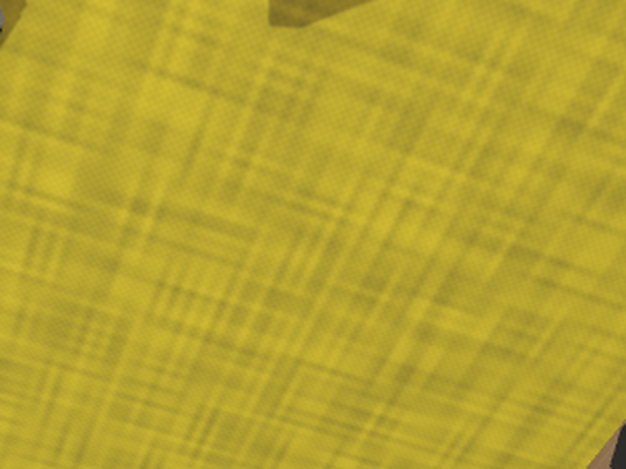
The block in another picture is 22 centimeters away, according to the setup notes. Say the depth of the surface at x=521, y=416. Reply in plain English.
Around 26.6 centimeters.

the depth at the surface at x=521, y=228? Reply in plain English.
Estimated at 23.1 centimeters.

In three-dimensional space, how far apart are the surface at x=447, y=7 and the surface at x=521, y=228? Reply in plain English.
Approximately 6.3 centimeters.

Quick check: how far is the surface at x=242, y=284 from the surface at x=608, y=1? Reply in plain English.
~11.3 centimeters

